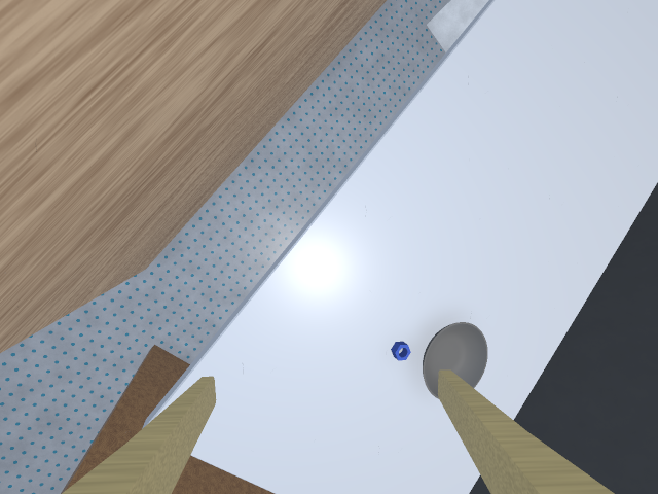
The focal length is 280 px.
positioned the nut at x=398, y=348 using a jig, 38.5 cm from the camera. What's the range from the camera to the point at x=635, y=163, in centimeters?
54.2
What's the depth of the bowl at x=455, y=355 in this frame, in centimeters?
43.1
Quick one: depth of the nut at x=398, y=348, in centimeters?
38.5
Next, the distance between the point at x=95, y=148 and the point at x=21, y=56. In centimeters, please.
8
